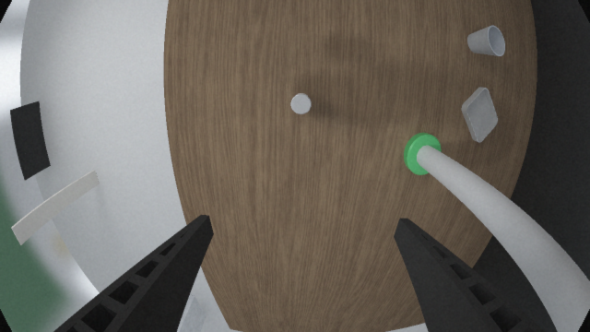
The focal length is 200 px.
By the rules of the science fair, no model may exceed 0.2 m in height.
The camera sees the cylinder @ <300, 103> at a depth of 0.29 m.
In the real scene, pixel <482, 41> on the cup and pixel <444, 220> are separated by 0.46 m, point to point.
